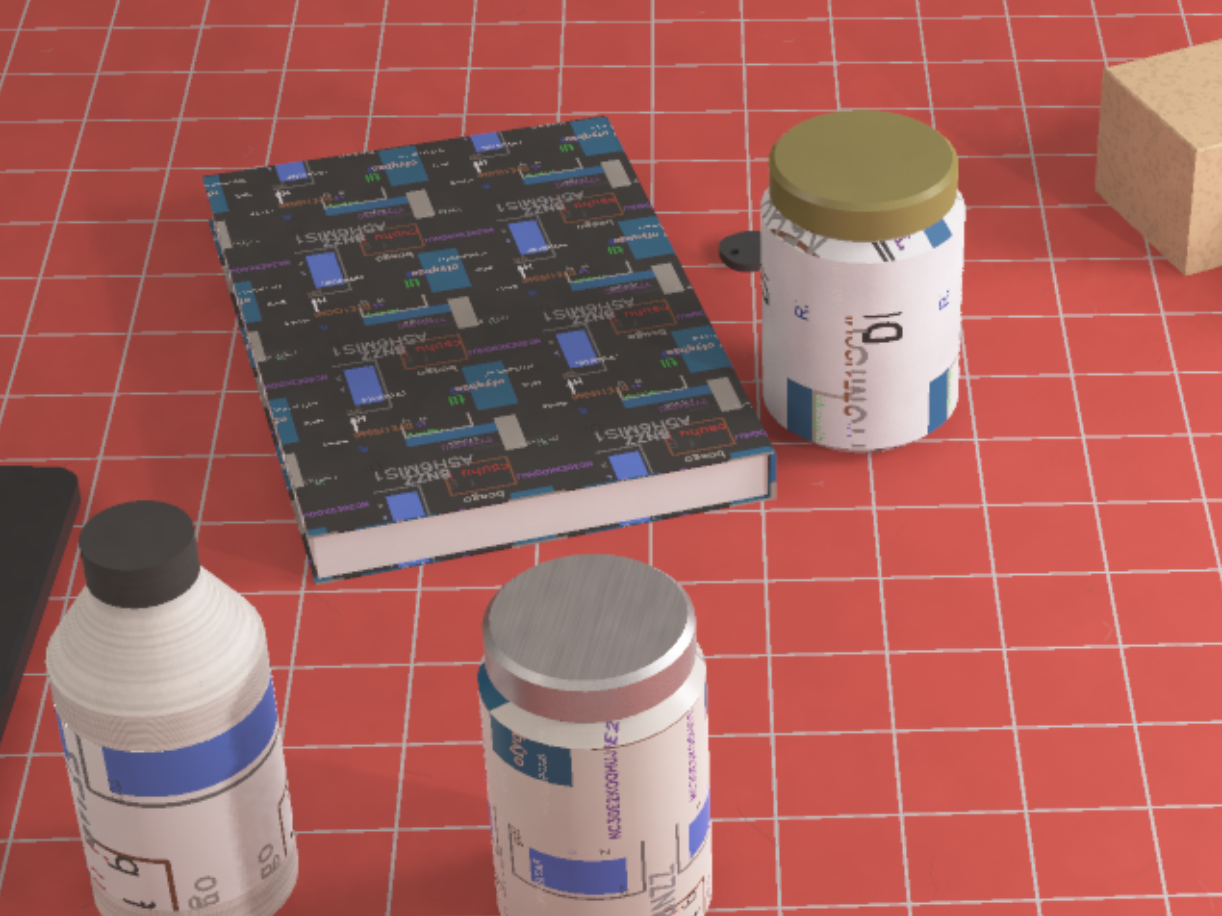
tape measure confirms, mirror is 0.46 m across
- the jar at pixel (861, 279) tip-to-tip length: 0.115 m
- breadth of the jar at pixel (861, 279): 0.066 m
